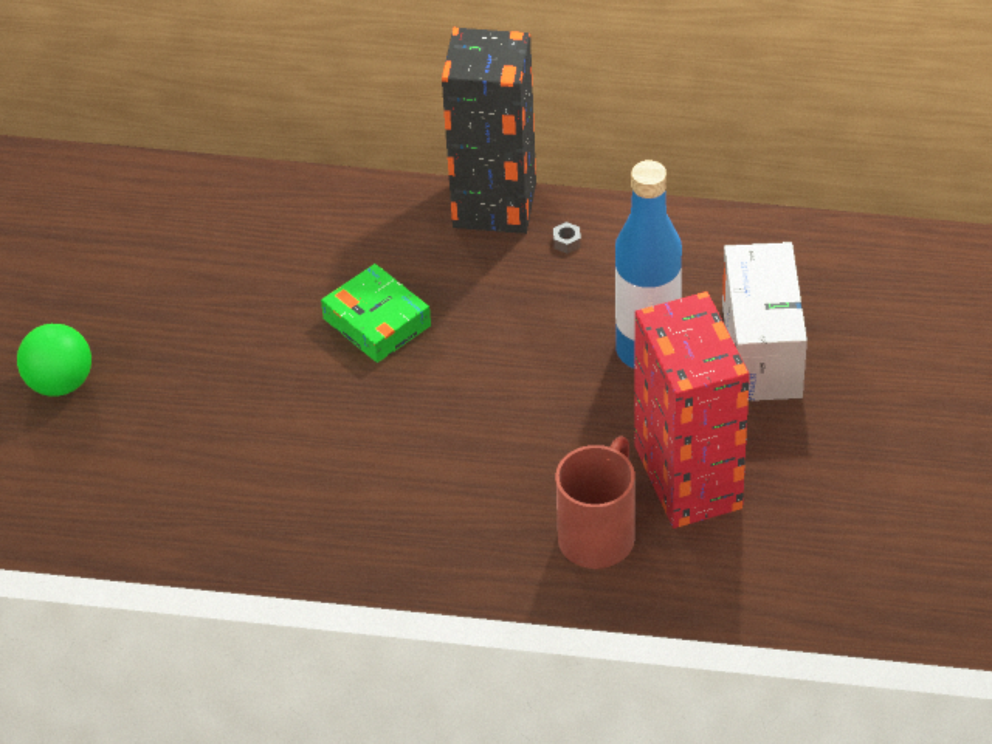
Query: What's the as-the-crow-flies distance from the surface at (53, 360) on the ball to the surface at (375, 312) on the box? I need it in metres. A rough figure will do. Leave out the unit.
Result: 0.3
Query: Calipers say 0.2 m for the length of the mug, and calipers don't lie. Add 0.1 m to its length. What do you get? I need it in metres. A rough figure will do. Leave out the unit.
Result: 0.3
